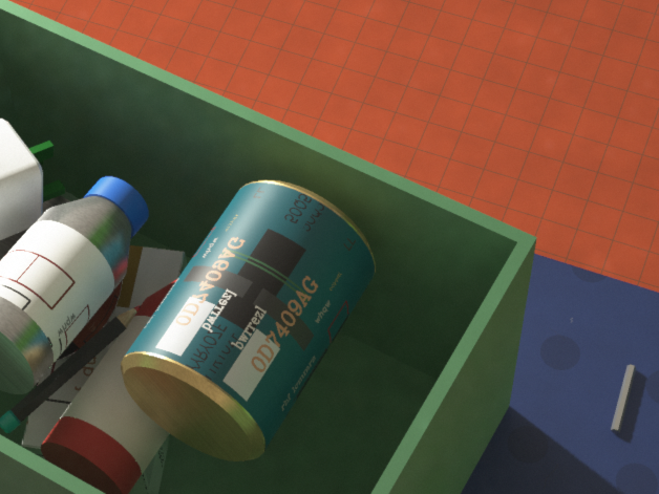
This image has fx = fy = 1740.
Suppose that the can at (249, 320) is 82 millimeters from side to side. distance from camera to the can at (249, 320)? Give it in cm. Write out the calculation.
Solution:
Physical size ≈ 8.2 cm (your figure)
Edge pixels: (182, 273), (318, 363)
Size in the image = √((318 - 182)² + (363 - 273)²) = 163 px
Distance = focal length · physical size / size in the image = 1740 · 8.2 / 163 = 87.5 cm
